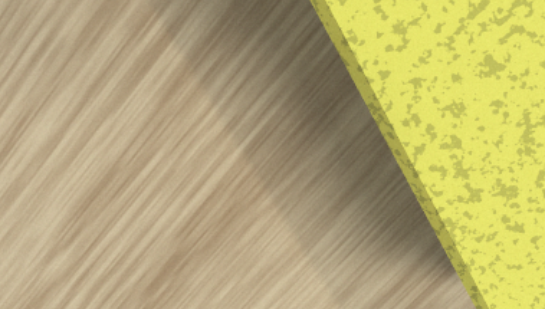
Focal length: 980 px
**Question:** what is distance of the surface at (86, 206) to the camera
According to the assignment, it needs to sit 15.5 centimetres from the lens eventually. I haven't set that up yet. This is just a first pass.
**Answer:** 17.7 centimetres

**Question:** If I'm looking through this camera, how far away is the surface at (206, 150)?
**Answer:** 17.2 centimetres

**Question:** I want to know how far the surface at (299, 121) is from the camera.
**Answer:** 16.9 centimetres

